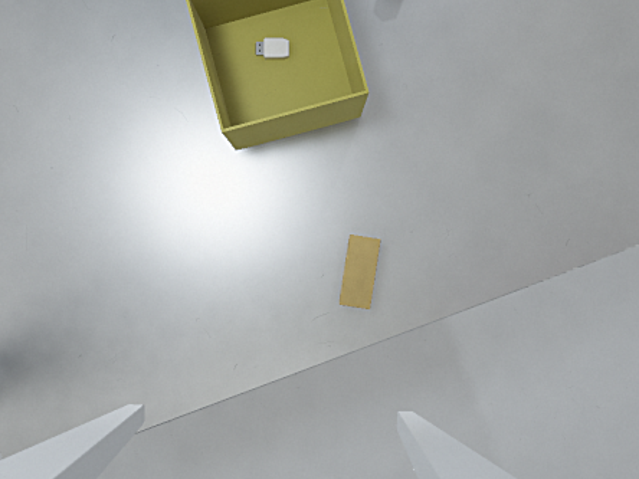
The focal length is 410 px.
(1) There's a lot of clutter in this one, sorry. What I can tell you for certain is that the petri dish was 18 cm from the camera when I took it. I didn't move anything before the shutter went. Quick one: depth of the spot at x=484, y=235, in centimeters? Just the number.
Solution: 43.8
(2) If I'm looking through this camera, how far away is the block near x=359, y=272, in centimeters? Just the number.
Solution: 41.8
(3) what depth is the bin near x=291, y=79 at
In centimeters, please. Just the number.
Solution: 43.7
